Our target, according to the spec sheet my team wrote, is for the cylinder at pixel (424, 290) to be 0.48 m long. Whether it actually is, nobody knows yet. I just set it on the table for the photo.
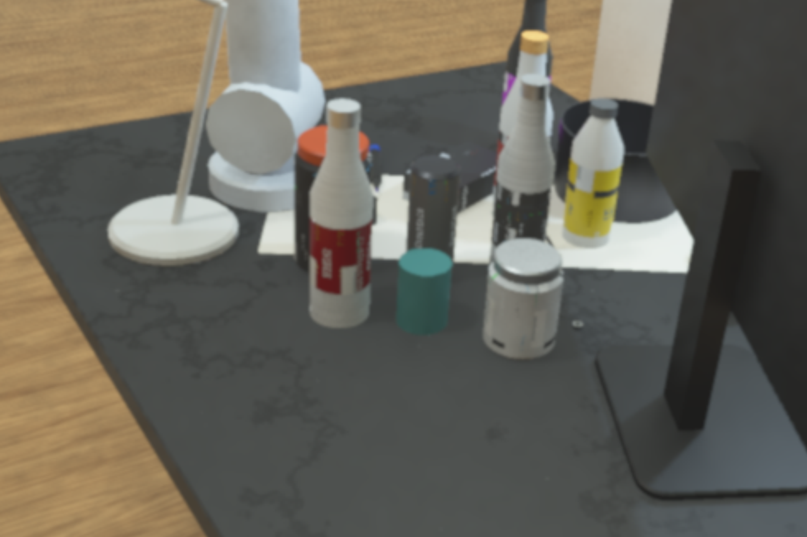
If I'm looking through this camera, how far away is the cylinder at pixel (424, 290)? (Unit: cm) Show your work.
True size ≈ 8.7 cm
Endpoints: (424, 249), (424, 335)
Size in pixels = 335 − 249 = 86 px
Focal length ≈ 1150 px
Depth = focal length × true size / size in pixels = 1150 × 8.7 / 86 = 116.3 cm
